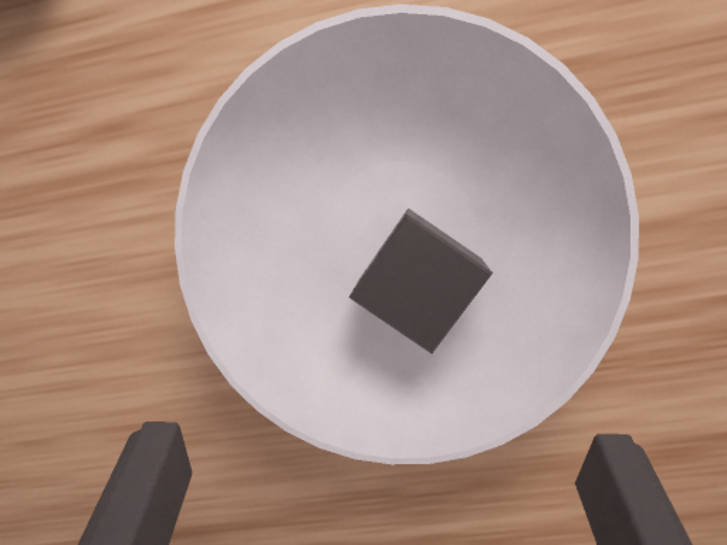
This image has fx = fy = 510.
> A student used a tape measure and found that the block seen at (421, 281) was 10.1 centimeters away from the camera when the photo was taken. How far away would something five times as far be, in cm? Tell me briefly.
That comes to 50.5 centimeters.
